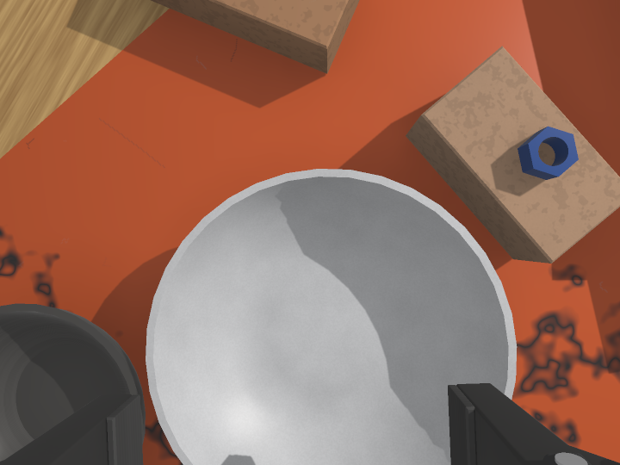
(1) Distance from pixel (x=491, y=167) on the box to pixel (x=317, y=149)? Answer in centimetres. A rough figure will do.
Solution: 8 centimeters
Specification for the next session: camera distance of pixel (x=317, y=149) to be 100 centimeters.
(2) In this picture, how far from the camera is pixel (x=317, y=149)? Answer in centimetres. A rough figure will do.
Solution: 19 centimeters
